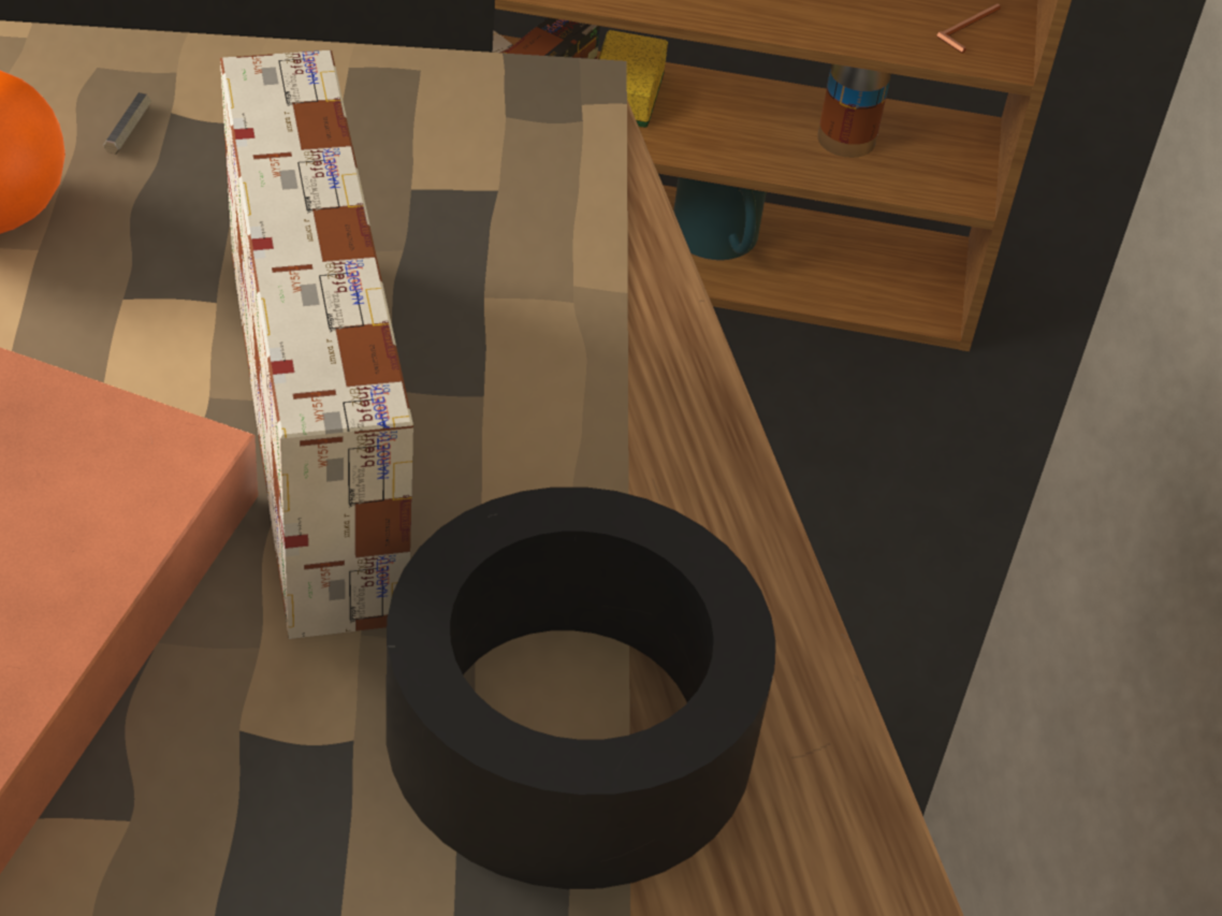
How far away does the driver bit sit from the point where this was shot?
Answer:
32in
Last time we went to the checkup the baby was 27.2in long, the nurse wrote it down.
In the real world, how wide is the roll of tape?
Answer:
4.2in
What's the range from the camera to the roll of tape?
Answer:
22.3in
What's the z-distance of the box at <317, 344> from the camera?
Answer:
24.2in
